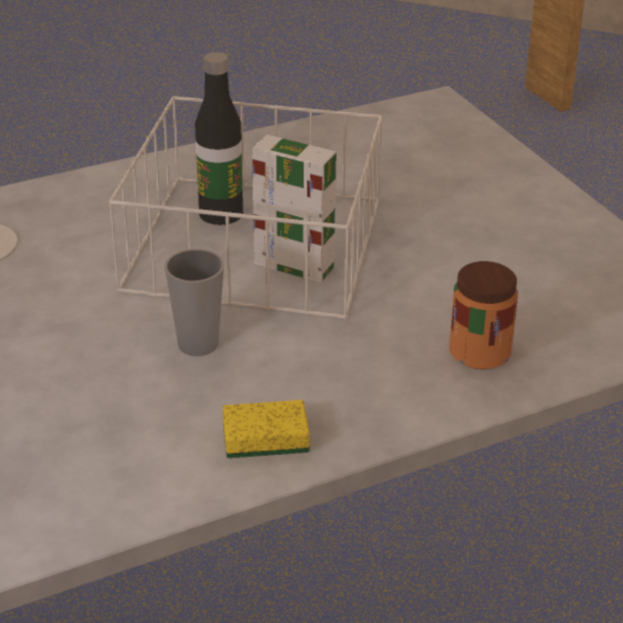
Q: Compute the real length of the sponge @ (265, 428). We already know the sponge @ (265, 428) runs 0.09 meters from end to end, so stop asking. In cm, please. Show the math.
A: Physical size ≈ 9.0 cm (from the question)
No estimate is needed, so the answer is 9.0 cm.
